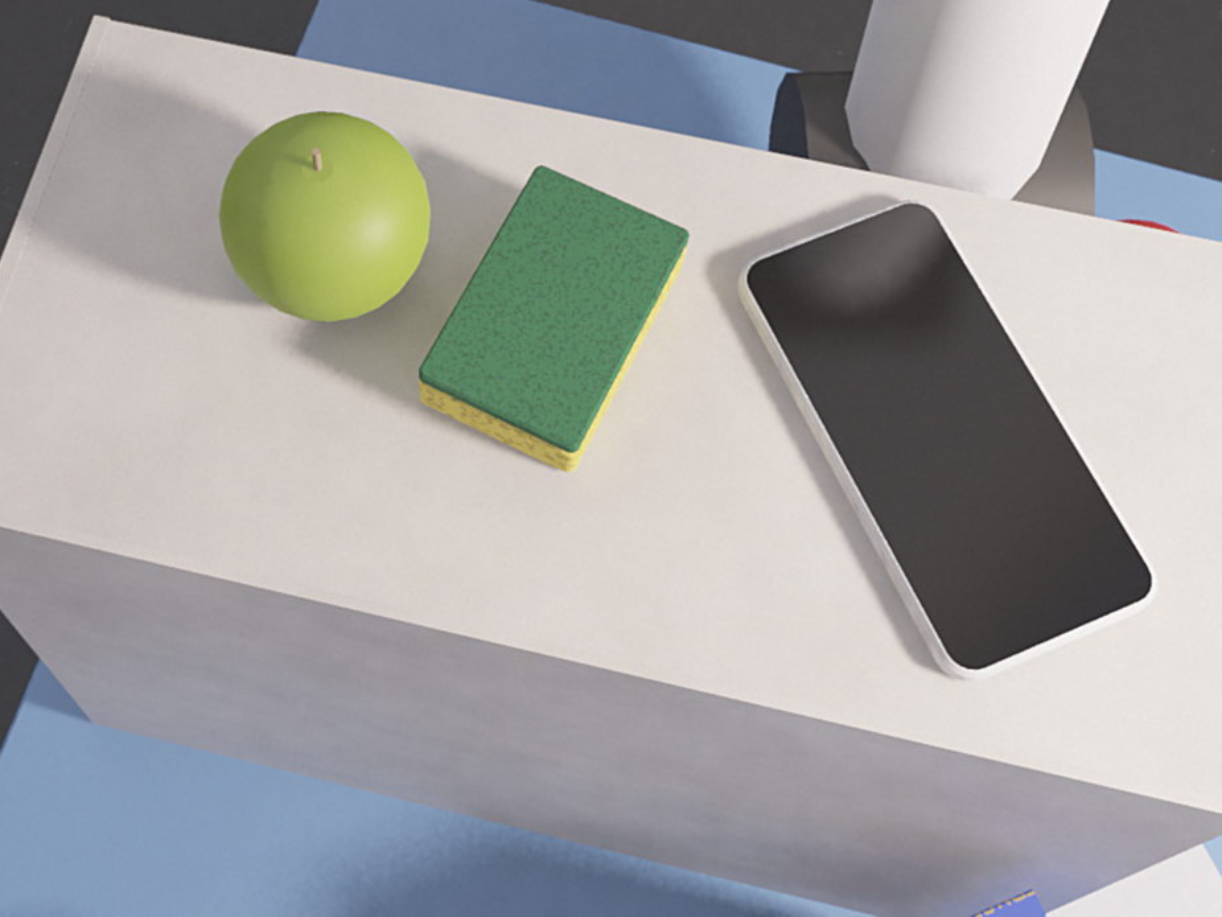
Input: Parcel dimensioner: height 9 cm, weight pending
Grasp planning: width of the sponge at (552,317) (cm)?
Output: Approx. 6 cm
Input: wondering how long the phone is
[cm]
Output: Approx. 15 cm
